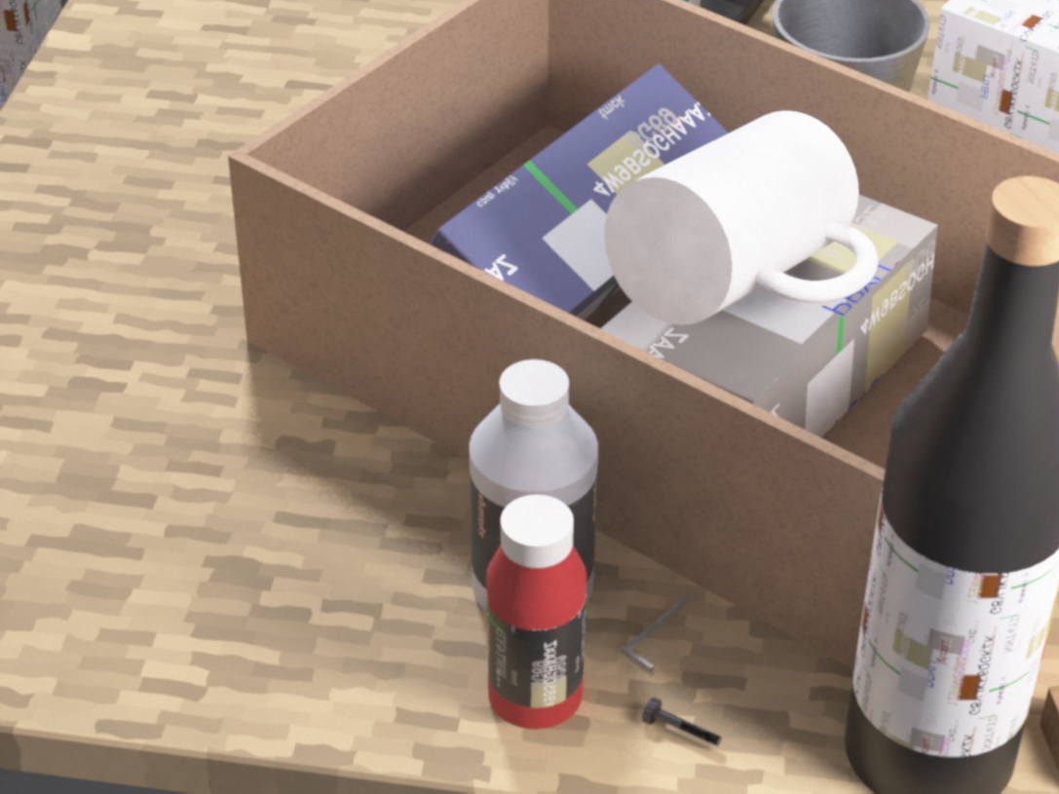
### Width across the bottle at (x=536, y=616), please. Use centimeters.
4.2 centimeters

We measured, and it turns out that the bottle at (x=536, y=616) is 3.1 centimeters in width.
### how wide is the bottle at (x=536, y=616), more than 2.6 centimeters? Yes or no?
Yes

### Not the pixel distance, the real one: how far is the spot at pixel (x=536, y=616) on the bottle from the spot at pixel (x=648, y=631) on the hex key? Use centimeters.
7.8 centimeters

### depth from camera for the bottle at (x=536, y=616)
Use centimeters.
70 centimeters

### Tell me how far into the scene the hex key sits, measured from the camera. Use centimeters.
76.8 centimeters

